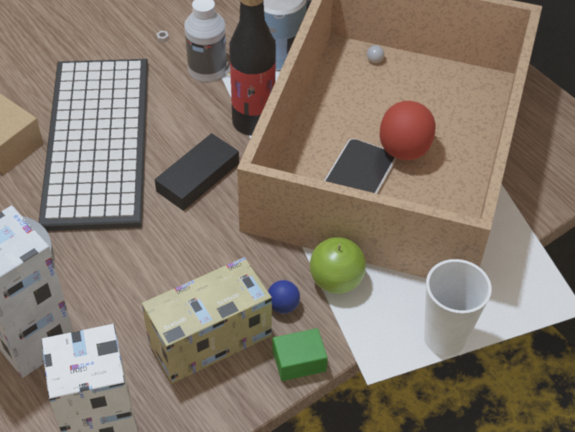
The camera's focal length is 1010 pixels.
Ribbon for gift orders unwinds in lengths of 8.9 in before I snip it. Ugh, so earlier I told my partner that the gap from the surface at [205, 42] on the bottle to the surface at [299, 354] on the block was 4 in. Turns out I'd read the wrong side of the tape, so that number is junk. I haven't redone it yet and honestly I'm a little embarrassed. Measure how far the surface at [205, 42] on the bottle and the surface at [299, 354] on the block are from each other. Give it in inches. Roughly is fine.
19
